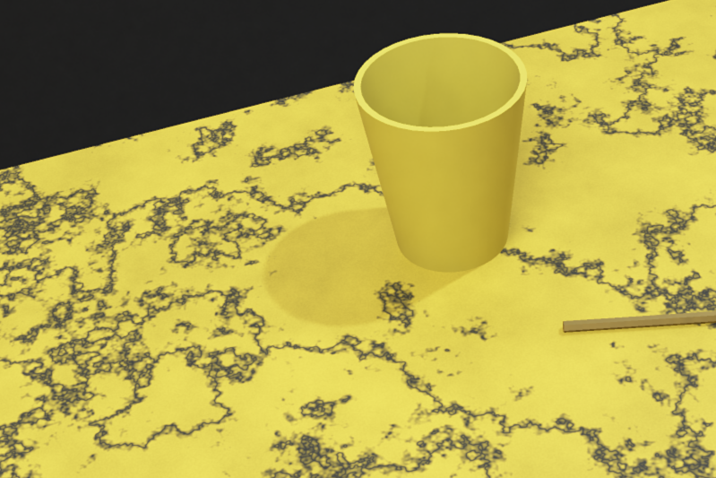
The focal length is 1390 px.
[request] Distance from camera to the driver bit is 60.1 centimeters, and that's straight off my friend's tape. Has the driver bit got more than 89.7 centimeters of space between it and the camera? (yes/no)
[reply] no
